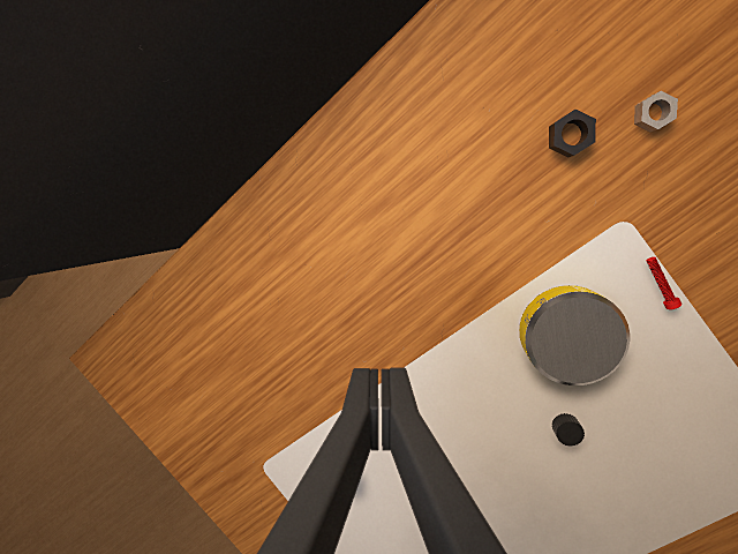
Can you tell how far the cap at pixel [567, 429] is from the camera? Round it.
39 cm

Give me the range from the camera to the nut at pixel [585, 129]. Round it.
34 cm

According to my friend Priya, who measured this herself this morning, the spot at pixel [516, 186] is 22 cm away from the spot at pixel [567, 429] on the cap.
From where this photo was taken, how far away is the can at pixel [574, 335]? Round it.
33 cm

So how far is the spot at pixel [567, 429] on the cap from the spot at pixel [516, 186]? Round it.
22 cm

